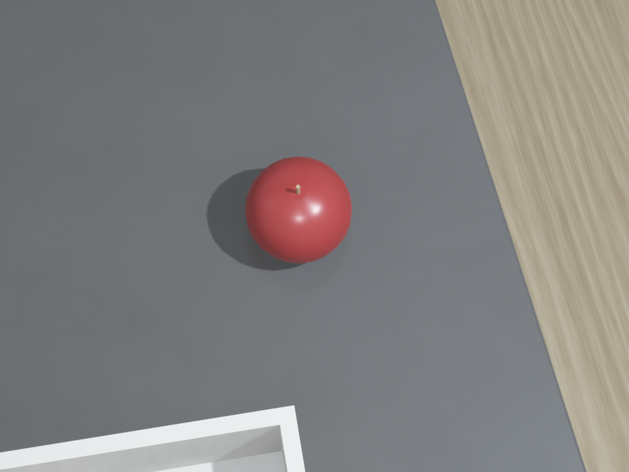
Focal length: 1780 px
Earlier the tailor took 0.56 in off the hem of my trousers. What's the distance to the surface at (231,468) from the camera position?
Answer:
44.2 in.
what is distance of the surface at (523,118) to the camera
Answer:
77.5 in.
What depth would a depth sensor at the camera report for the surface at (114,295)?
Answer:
45.8 in.
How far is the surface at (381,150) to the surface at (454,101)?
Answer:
2.4 in.
